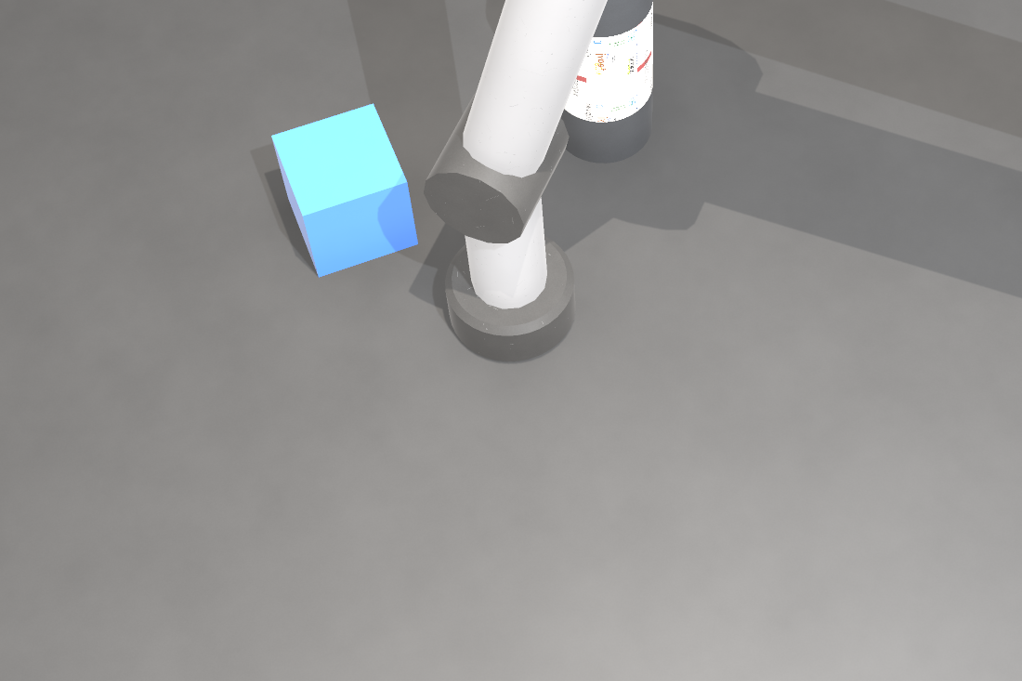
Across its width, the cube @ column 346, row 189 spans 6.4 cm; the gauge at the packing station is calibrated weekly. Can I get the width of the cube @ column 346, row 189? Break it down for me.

Real span: about 6.4 cm (from the question)
No estimate is needed, so the answer is 6.4 cm.
